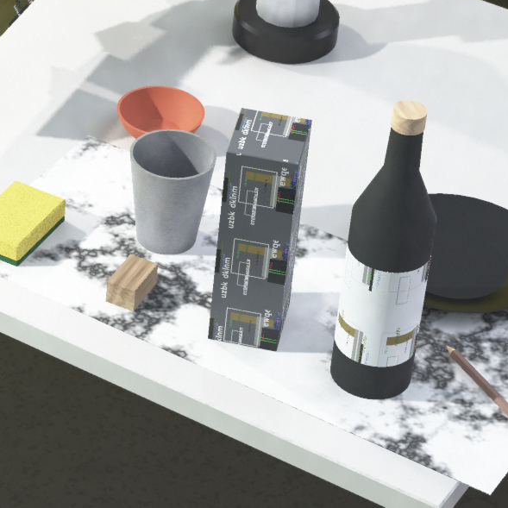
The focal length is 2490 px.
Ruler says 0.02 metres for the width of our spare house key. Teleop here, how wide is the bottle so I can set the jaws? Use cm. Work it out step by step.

Distance: about 223.9 cm
Edges: (347, 243), (431, 256)
Apparent size = sqrt((431 - 347)^2 + (256 - 243)^2) = 85 px
True size = distance * apparent size / focal length = 223.9 * 85 / 2490 = 7.6 cm
